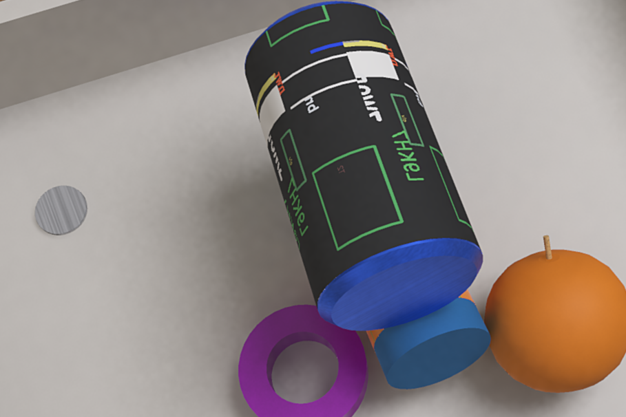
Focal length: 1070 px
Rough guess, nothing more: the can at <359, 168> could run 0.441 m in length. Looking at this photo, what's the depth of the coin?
Approx. 0.518 m
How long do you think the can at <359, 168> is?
Approx. 0.133 m
